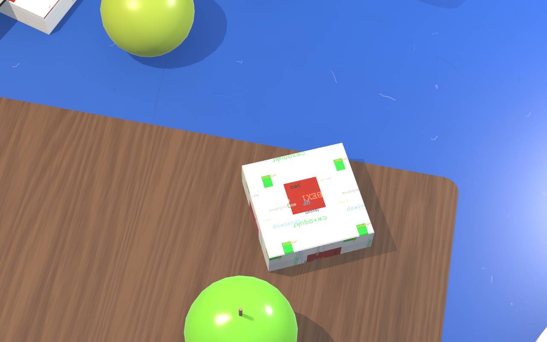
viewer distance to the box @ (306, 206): 72.8 centimeters
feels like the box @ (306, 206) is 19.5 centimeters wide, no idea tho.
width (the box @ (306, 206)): 8.3 centimeters
